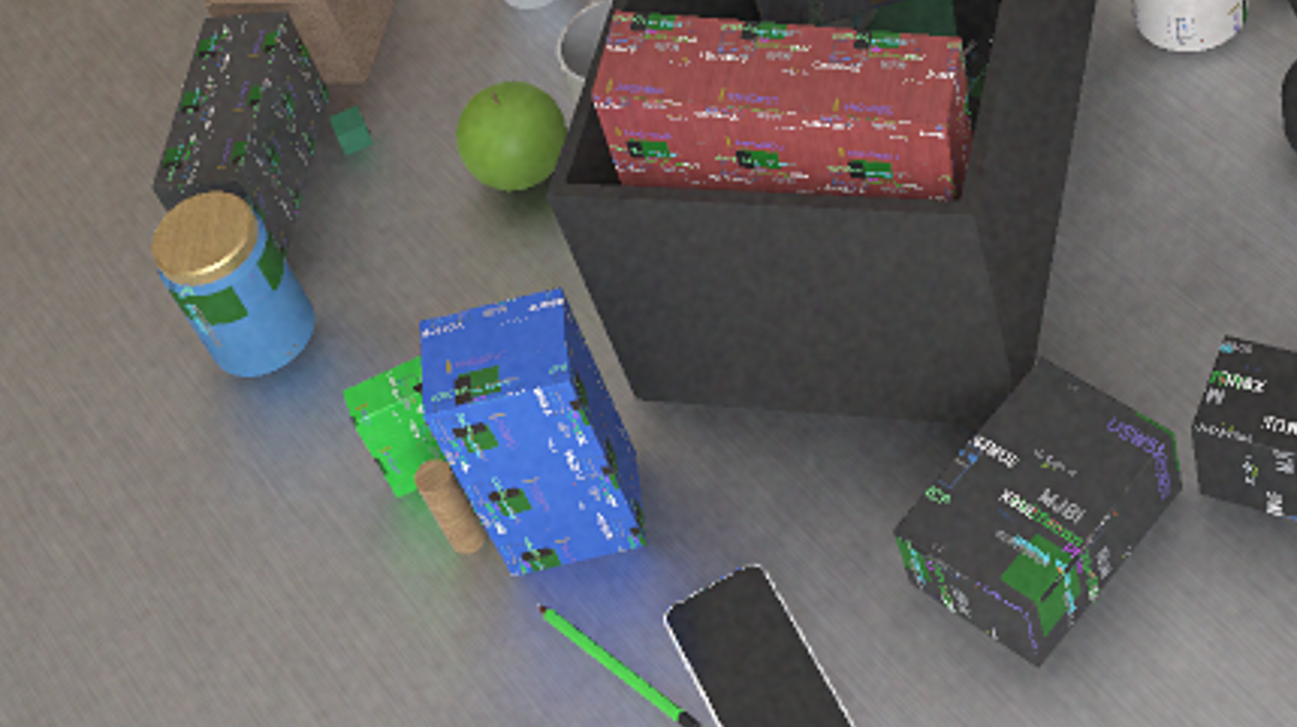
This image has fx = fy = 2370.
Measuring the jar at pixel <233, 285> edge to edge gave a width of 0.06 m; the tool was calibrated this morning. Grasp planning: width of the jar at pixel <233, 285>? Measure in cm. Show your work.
True size ≈ 6.0 cm (from the question)
Answer: 6.0 cm
